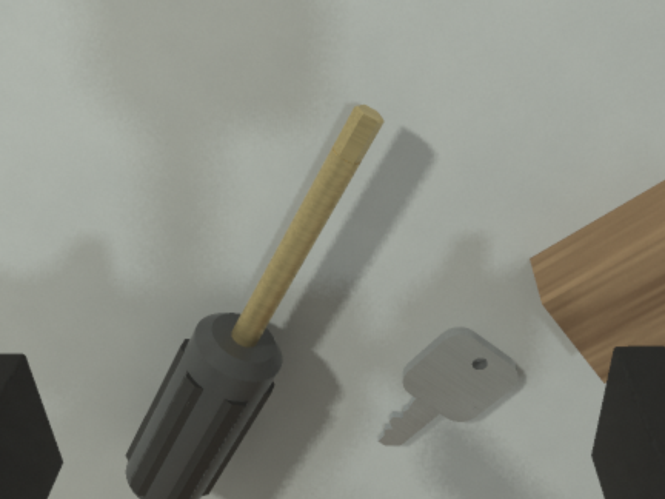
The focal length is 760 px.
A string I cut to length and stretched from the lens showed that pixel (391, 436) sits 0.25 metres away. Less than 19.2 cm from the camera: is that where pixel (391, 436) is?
No.
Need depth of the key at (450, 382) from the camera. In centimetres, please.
23.5 cm.
